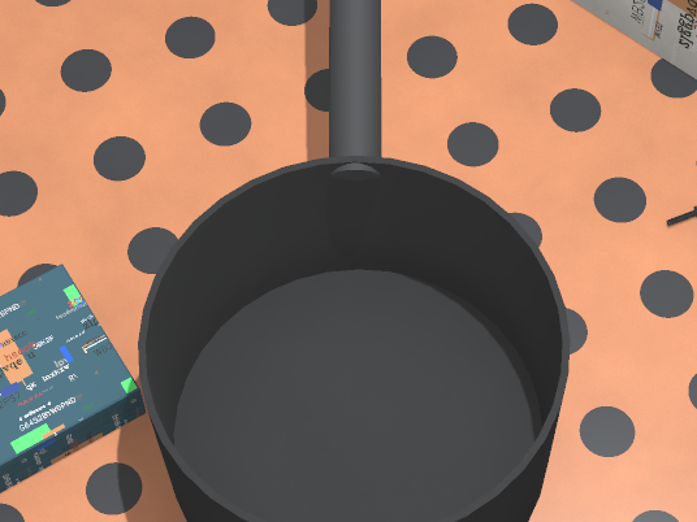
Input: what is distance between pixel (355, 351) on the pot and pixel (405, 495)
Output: ~7.1 cm
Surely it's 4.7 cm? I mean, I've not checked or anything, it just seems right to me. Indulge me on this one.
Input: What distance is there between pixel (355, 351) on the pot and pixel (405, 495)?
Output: About 7.1 cm, straight-line.
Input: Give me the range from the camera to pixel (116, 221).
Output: Maybe 98.5 cm.
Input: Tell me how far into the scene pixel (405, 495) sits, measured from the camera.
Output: Its depth is about 91.6 cm.
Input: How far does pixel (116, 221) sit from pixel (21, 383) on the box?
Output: It comes to 10.2 cm.
